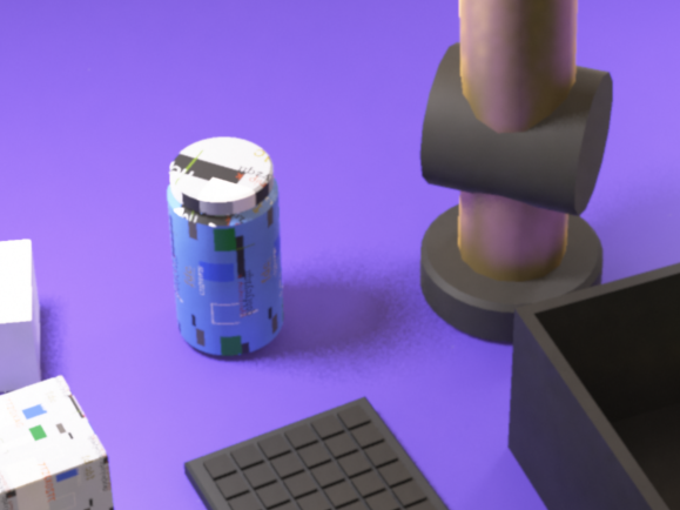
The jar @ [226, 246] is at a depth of 1385 mm.
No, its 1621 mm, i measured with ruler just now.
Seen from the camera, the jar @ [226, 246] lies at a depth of 1621 mm.
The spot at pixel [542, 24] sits 1528 mm from the camera.
